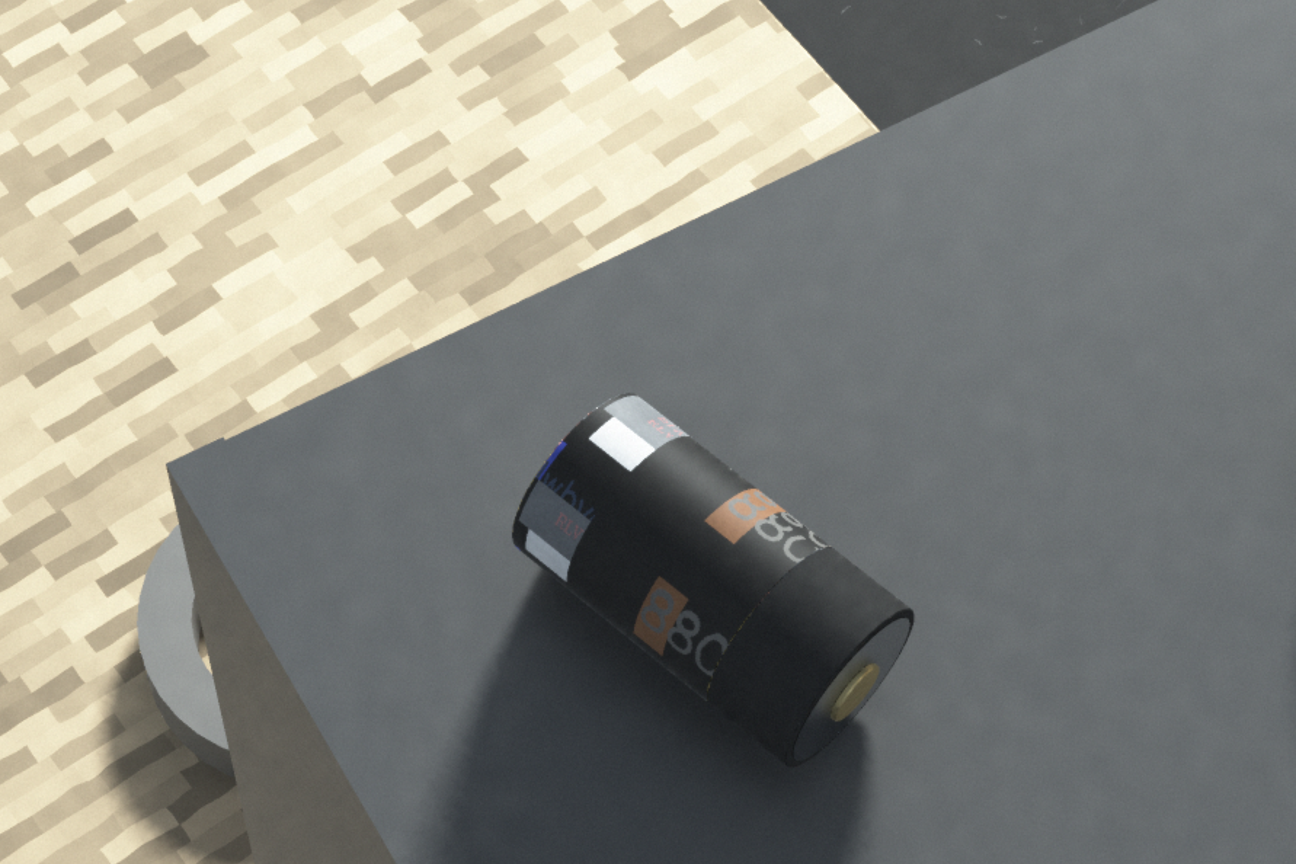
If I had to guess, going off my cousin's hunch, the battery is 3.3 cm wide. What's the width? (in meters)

0.032 m

